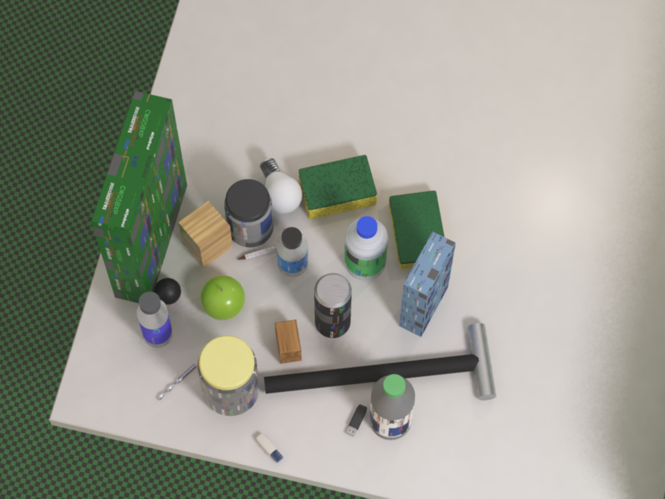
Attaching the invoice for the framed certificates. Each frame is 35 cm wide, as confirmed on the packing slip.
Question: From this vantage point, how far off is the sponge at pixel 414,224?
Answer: 264 cm

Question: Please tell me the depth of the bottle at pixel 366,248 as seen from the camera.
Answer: 253 cm

